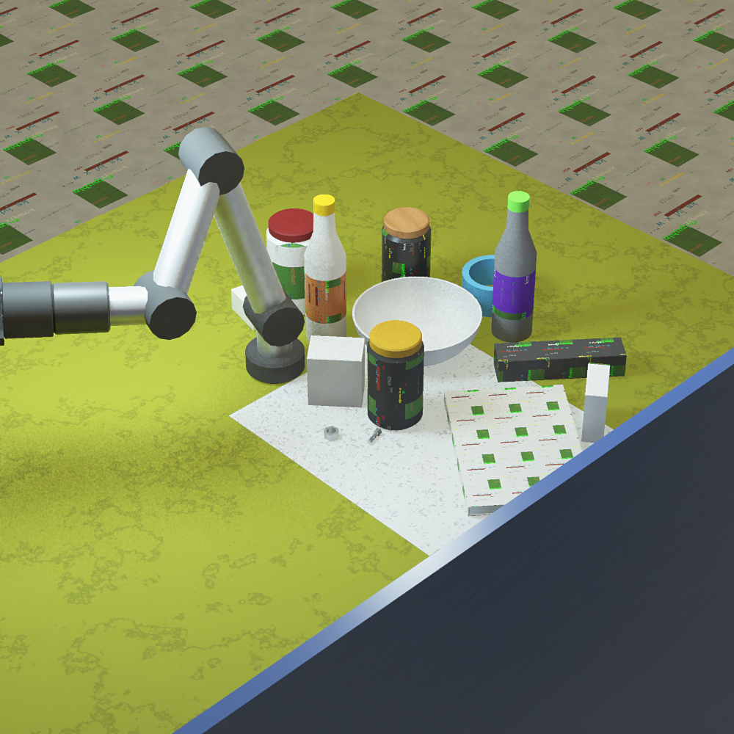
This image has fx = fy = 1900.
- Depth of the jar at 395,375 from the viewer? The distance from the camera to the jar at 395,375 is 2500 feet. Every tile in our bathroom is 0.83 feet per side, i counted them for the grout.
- It looks closer to 8.4 feet, so I'd double-check that 2500 feet.
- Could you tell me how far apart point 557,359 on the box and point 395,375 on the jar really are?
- 0.9 feet
